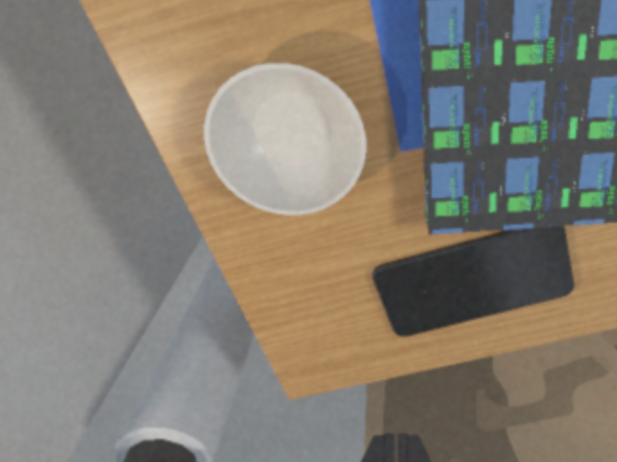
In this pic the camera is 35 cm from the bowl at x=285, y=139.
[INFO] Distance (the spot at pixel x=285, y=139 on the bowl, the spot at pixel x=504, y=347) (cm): 25.5
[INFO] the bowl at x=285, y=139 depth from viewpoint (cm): 35
